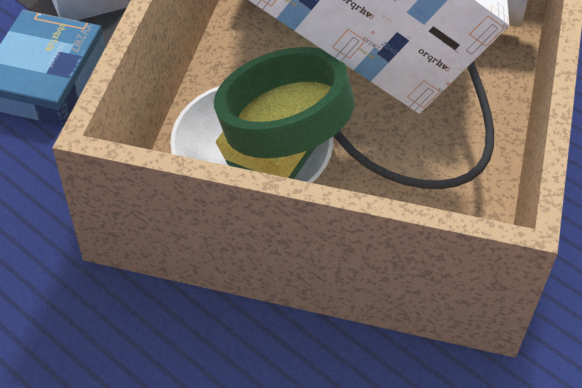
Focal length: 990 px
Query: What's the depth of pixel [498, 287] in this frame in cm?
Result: 59 cm.
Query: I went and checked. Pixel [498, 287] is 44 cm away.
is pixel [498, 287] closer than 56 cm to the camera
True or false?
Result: True.
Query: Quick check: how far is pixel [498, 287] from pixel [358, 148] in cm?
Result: 15 cm.
